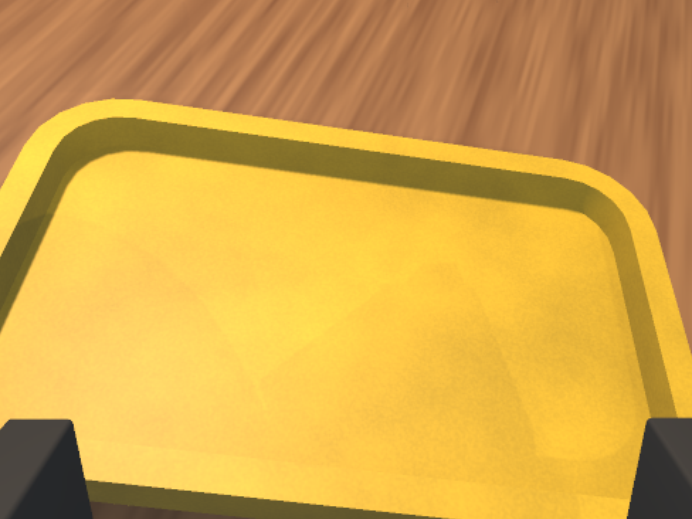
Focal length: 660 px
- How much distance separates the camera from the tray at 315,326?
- 15.8 centimetres.
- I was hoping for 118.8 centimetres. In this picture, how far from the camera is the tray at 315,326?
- Somewhere near 15.8 centimetres.
